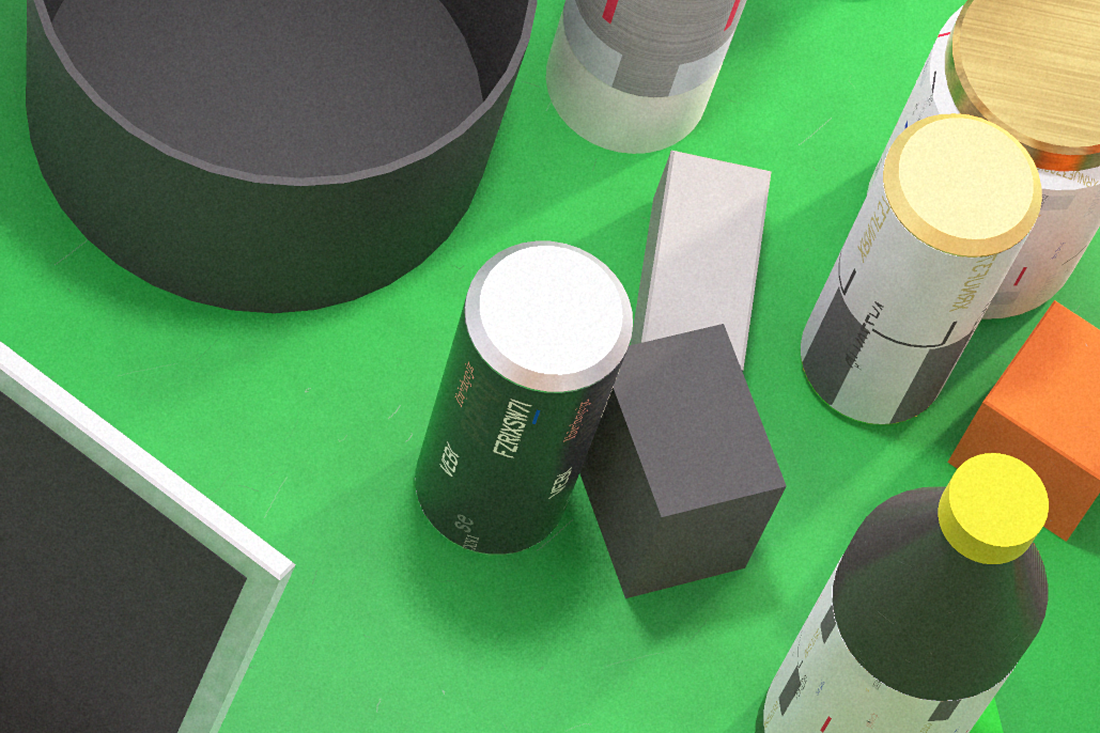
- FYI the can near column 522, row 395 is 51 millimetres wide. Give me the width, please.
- 51 millimetres
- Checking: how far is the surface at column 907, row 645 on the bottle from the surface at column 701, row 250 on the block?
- Around 217 millimetres
